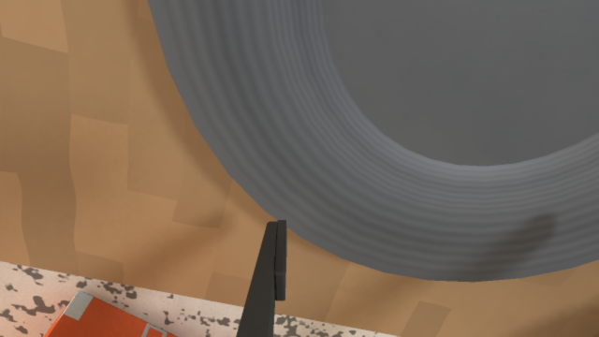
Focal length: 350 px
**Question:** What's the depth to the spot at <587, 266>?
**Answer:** 132 mm

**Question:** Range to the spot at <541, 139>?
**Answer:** 102 mm

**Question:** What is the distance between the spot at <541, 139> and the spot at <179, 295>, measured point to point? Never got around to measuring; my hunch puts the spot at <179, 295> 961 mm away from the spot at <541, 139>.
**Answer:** 139 mm

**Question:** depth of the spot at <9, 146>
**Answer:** 108 mm

